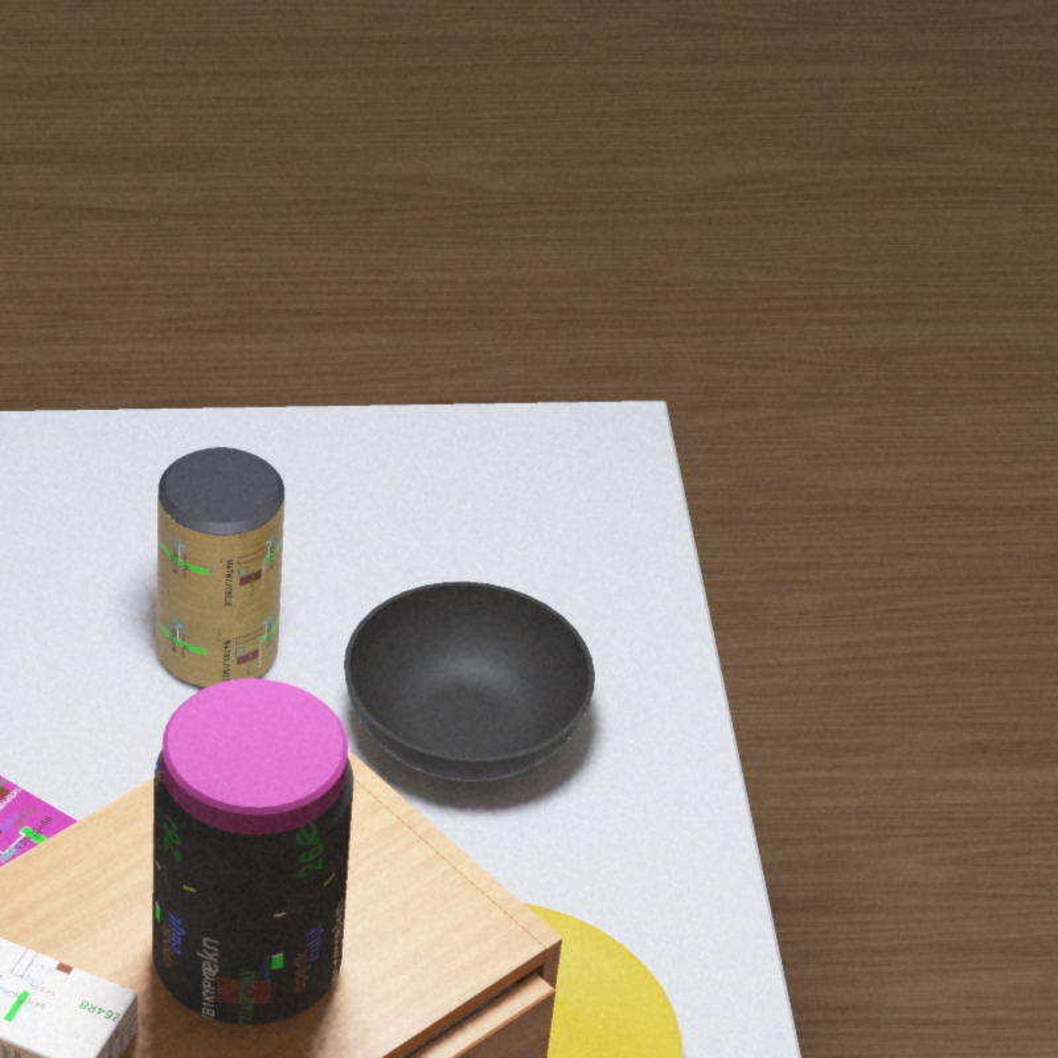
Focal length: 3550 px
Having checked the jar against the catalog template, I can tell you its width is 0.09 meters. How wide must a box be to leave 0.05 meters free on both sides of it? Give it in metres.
0.19 meters
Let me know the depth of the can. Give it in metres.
2.25 meters
